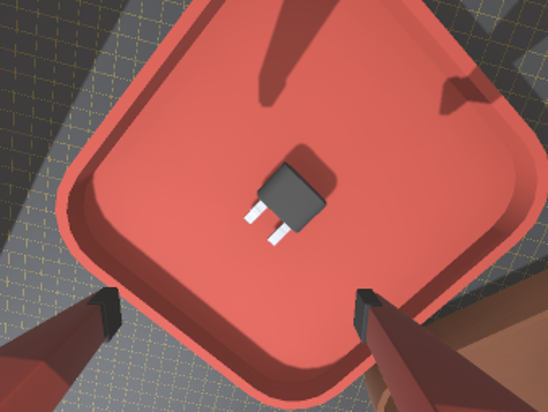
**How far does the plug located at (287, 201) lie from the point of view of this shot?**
0.236 m

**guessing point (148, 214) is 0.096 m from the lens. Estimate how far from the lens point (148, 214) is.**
0.257 m

